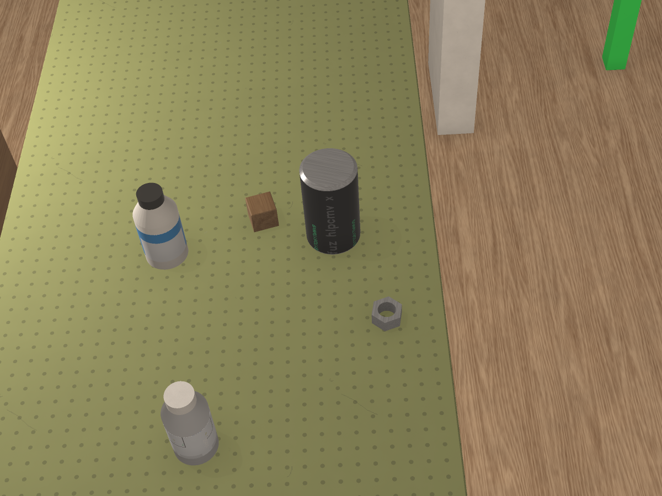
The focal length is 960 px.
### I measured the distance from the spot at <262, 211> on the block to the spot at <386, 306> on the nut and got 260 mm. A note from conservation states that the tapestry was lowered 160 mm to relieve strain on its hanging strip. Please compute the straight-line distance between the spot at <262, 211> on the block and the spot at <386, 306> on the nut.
260 mm

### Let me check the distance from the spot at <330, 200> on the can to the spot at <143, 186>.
284 mm

